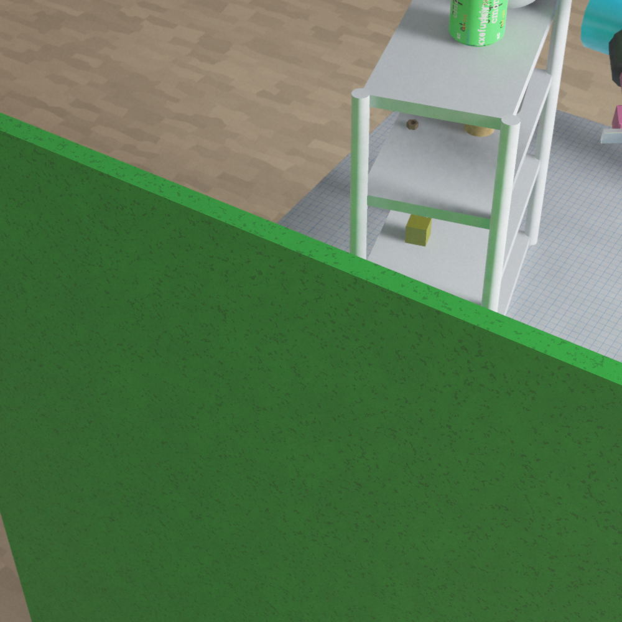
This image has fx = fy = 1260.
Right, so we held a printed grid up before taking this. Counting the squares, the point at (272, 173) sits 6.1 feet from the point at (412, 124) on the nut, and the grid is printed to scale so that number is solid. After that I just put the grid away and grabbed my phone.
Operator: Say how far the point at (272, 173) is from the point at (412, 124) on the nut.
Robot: 6.1 feet
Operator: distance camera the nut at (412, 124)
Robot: approximately 5.6 feet
